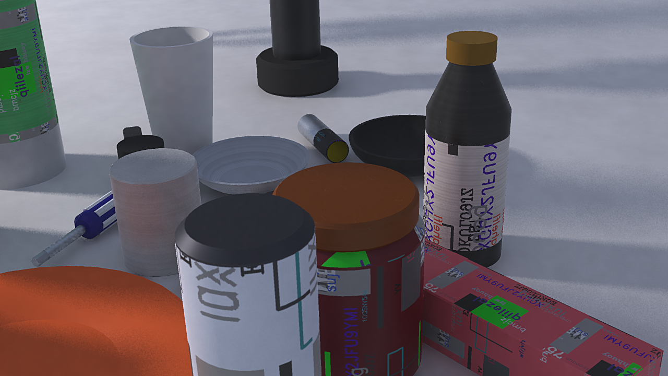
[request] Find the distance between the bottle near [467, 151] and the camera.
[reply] 0.478 m
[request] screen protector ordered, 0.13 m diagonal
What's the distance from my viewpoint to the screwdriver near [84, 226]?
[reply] 0.556 m
